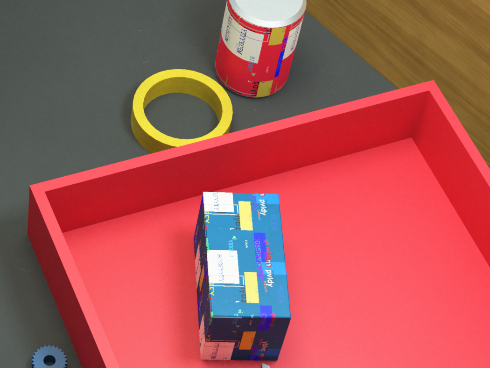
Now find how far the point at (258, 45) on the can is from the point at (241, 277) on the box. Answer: 0.26 meters
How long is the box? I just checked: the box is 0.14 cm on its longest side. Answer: Roughly 0.14 meters. The 0.14 cm figure must have the wrong number or unit.
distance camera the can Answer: 1.4 meters
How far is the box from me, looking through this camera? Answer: 1.25 meters
